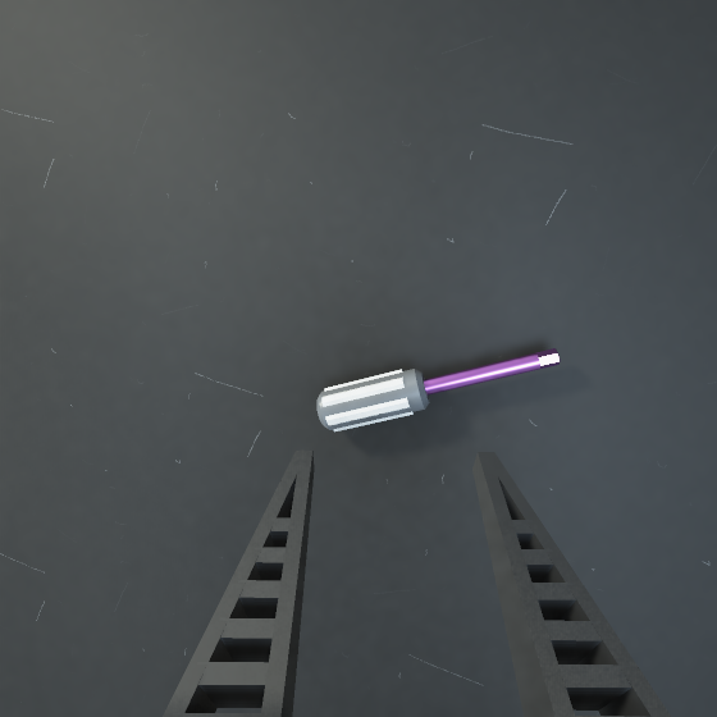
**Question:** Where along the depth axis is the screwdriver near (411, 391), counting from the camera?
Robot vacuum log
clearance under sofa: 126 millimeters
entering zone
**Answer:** about 228 millimeters

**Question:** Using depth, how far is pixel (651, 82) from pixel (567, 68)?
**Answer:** about 40 millimeters

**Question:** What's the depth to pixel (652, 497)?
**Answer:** about 234 millimeters

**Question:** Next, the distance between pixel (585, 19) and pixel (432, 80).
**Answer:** about 78 millimeters

